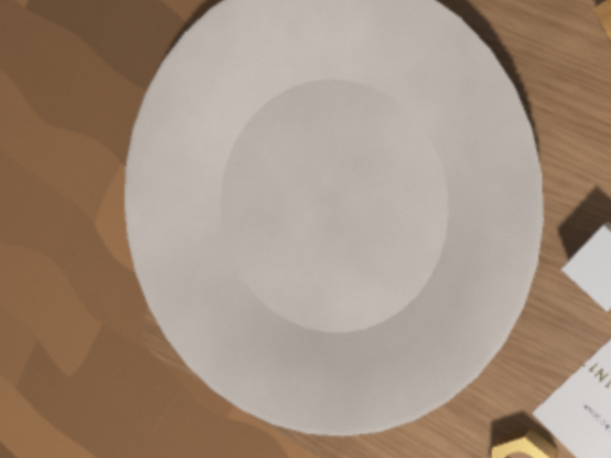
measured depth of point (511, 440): 29.2 cm
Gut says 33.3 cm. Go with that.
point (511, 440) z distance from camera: 29.2 cm
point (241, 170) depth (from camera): 35.5 cm
